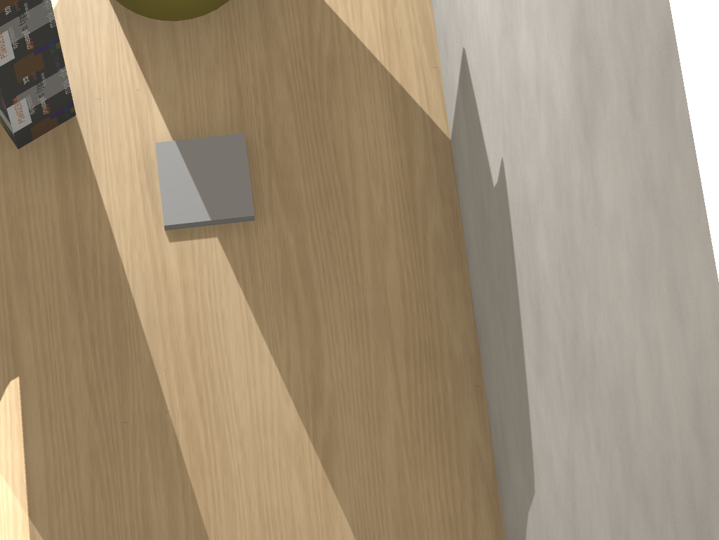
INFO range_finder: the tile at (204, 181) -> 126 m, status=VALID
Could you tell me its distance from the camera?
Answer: 126 m can't be right. It looks like about 126cm.
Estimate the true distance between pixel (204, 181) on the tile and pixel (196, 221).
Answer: My estimate is 2cm.
